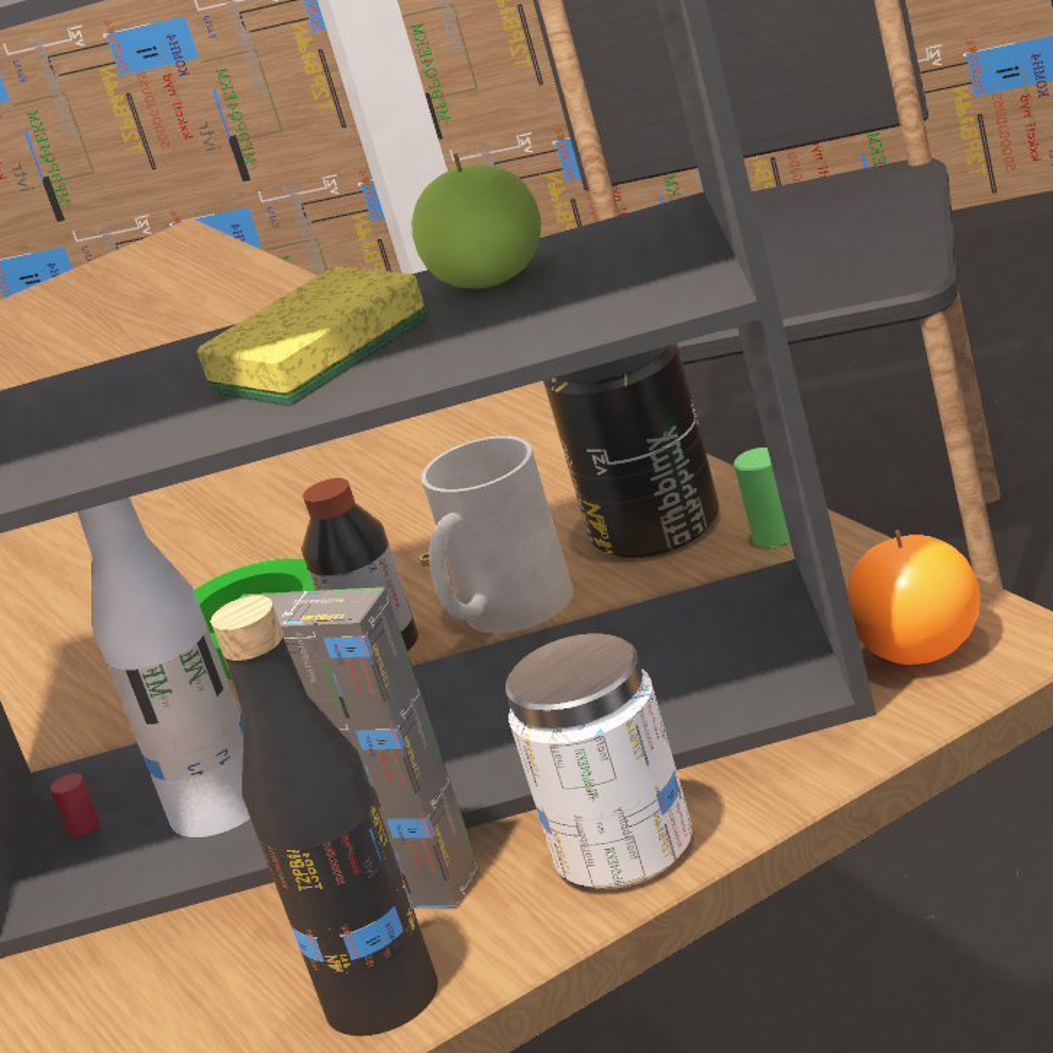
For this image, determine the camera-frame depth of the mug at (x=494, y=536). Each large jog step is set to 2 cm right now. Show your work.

Physical size ~ 12.5 cm
Opposite edges: (461, 445), (516, 630)
Size in pixels = sqrt((516 - 461)**2 + (630 - 445)**2) = 193 px
Focal length ~ 2480 px
Distance = focal length * physical size / size in pixels = 2480 * 12.5 / 193 = 160.6 cm
